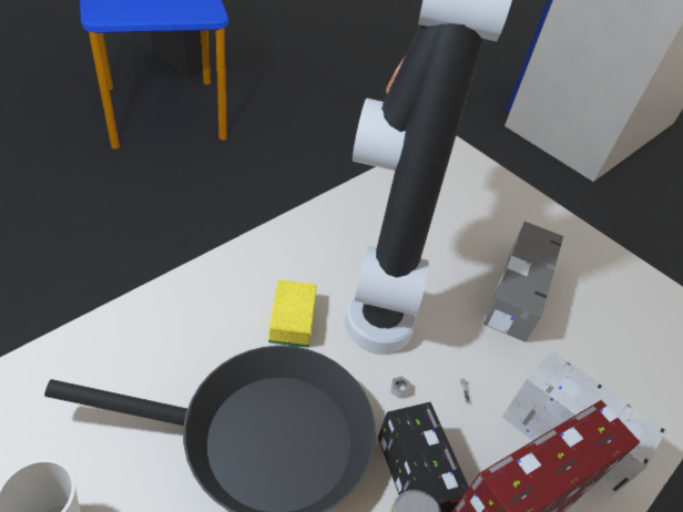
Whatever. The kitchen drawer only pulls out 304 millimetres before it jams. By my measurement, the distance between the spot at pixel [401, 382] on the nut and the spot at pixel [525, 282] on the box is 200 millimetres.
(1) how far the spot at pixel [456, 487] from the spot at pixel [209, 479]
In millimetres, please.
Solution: 225
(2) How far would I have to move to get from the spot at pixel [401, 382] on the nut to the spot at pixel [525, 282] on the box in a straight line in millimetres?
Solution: 200
